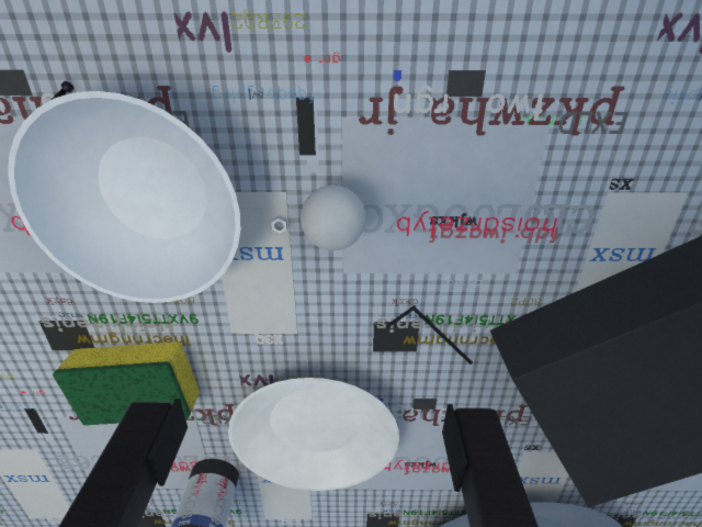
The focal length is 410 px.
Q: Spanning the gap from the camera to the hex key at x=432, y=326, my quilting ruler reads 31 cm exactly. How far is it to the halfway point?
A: 15.5 cm.
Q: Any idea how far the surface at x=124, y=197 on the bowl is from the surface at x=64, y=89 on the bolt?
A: 6.5 cm.
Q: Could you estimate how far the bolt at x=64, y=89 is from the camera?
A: 22.6 cm.
